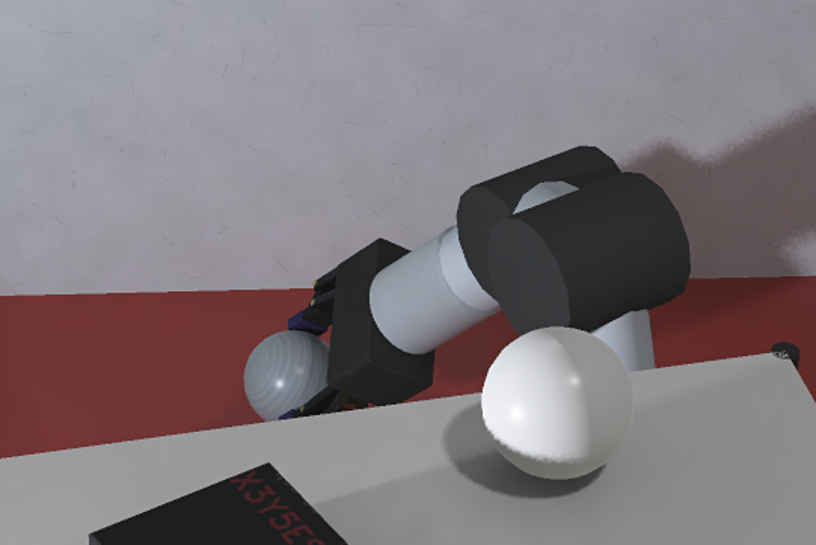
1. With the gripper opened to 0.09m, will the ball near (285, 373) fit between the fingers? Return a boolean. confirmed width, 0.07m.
true
